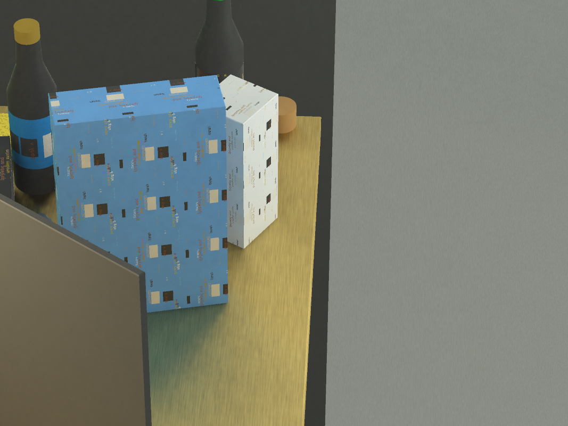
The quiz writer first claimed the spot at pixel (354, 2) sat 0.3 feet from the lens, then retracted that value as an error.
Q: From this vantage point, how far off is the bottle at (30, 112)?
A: approx. 8.8 feet
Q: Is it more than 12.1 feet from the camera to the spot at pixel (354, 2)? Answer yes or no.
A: yes
